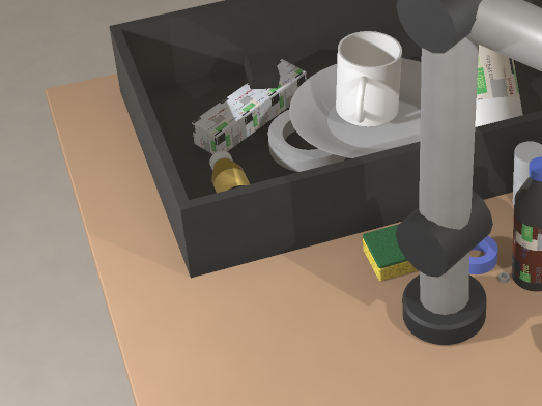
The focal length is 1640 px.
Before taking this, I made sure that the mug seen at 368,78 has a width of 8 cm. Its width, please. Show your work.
Real size ≈ 8.0 cm (from the question)
There's nothing to calculate: the width is 8.0 cm.
